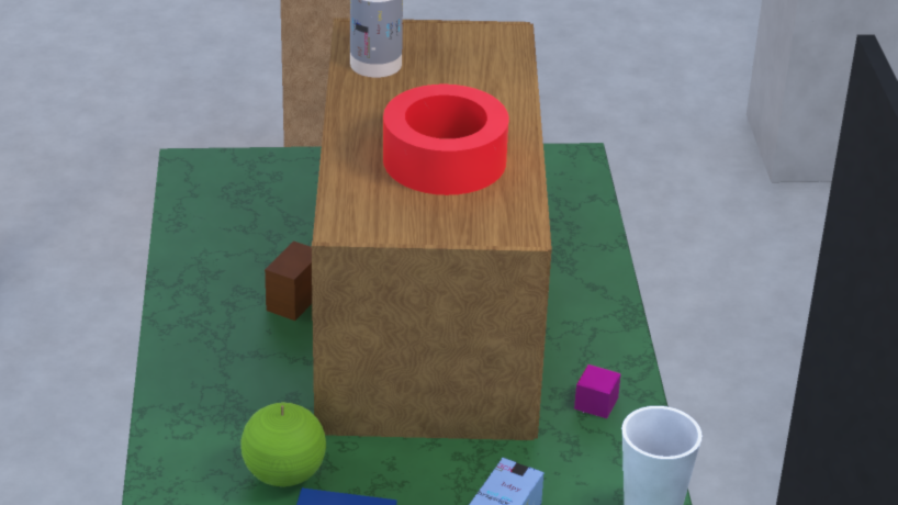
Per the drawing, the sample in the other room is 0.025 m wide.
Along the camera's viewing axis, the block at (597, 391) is 1.8 m out.
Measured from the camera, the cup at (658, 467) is 1.6 m away.
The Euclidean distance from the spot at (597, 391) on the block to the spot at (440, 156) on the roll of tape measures 0.3 m.
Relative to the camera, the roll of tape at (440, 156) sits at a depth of 1.7 m.
